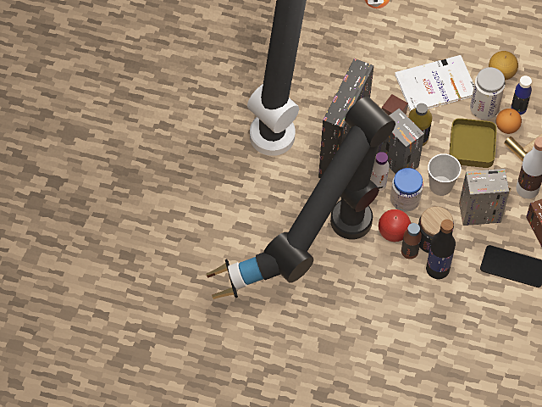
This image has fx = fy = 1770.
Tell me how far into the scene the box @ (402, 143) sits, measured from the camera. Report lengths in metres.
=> ~4.44 metres
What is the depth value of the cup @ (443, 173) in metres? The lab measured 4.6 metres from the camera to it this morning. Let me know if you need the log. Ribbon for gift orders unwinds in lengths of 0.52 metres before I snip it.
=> 4.6 metres
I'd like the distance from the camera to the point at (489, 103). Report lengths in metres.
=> ~4.63 metres
